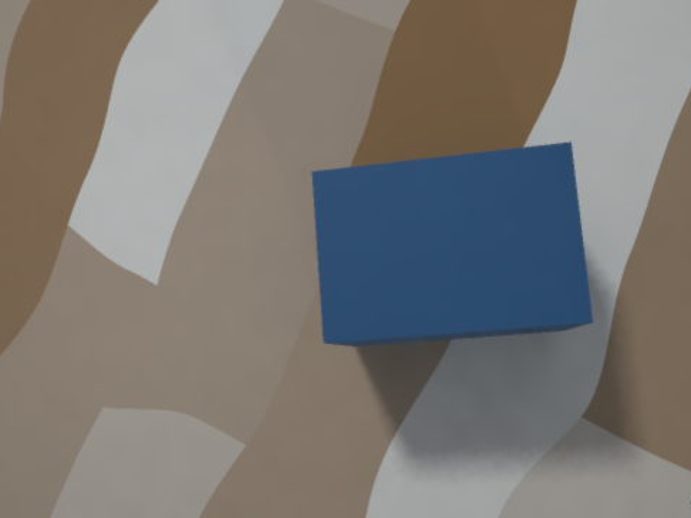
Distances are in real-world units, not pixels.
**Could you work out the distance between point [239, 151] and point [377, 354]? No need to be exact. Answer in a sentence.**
Point [239, 151] and point [377, 354] are 8 centimeters apart.

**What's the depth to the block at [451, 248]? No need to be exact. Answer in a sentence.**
Measured from the camera, the block at [451, 248] is 18 centimeters away.

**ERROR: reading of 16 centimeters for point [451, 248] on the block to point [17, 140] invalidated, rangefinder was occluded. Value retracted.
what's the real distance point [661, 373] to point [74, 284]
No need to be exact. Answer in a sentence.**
Point [661, 373] and point [74, 284] are 19 centimeters apart.

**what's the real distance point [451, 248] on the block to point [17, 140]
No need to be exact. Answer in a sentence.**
The direct distance between point [451, 248] on the block and point [17, 140] works out to 17 centimeters.

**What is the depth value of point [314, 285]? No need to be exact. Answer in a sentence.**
The depth at point [314, 285] is 23 centimeters.

